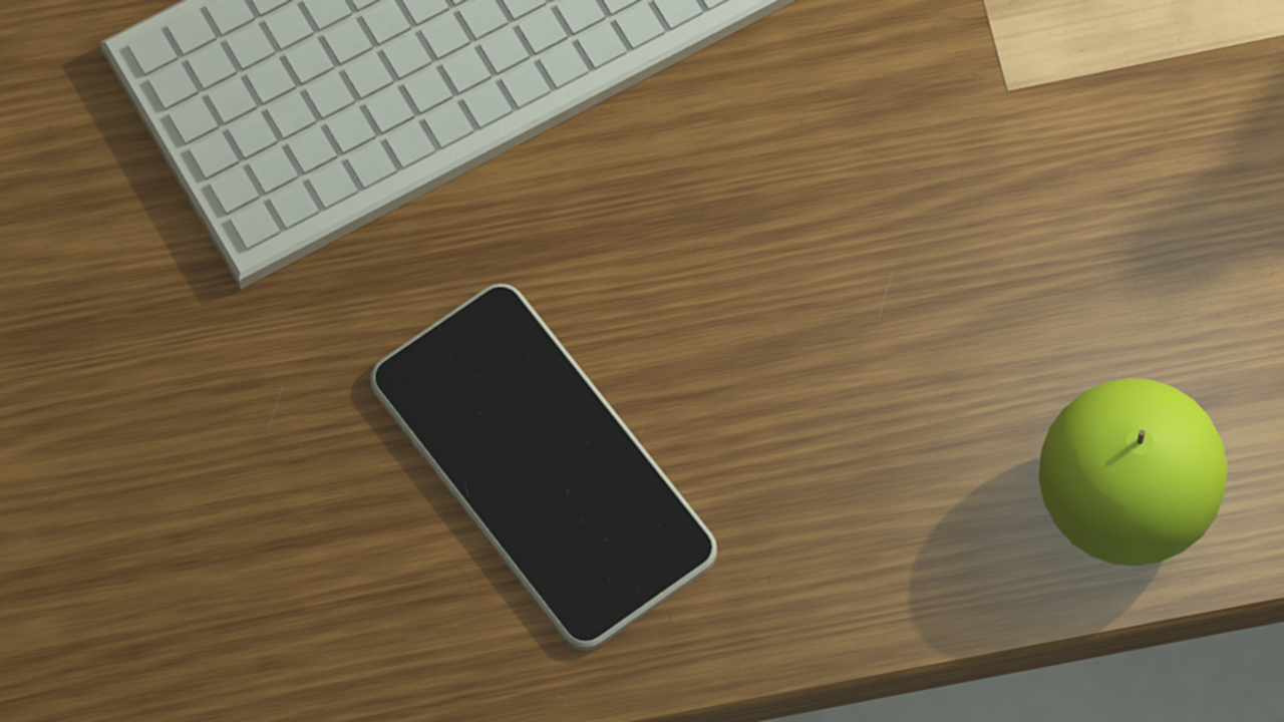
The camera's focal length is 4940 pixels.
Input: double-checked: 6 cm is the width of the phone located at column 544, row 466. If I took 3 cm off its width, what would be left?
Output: 3 cm
